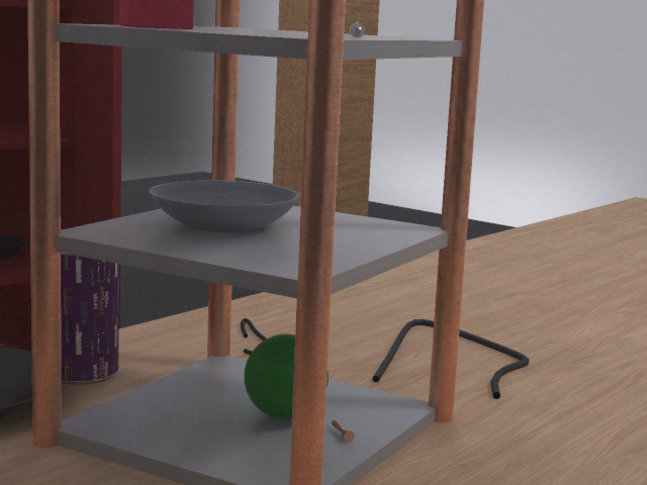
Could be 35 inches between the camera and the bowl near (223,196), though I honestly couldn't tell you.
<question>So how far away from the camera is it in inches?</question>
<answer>Around 34.5 inches</answer>
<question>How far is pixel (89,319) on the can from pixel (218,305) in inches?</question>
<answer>Around 4.8 inches</answer>
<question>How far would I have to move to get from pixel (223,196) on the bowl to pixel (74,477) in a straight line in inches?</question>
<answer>Around 10.1 inches</answer>
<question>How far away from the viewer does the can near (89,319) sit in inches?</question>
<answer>Around 36.1 inches</answer>
